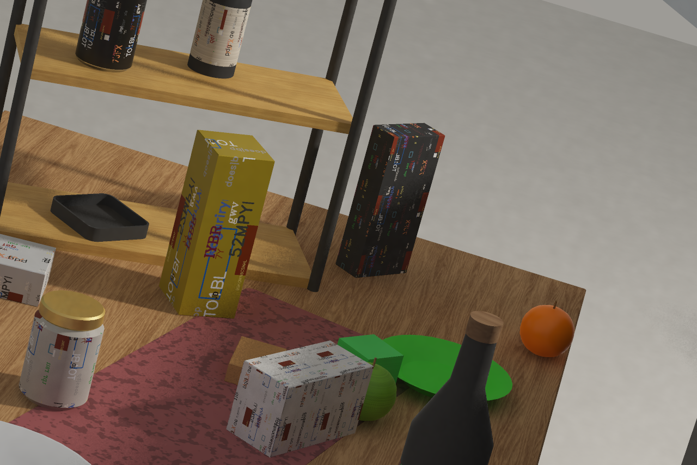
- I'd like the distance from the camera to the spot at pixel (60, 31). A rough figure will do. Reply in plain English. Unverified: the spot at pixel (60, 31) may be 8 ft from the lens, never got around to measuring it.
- Roughly 9 ft.
